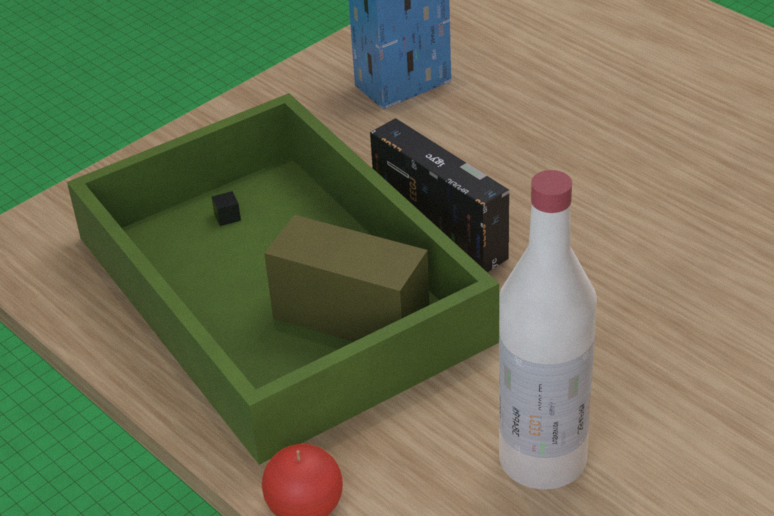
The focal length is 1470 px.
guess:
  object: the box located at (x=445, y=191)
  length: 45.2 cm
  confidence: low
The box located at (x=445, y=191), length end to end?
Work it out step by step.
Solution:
Distance from the camera ≈ 147.1 cm
Edges: (382, 126), (509, 240)
Span in the image = √((509 - 382)² + (240 - 126)²) = 171 px
True span = distance from the camera × span in the image / focal length = 147.1 × 171 / 1470 = 17.1 cm
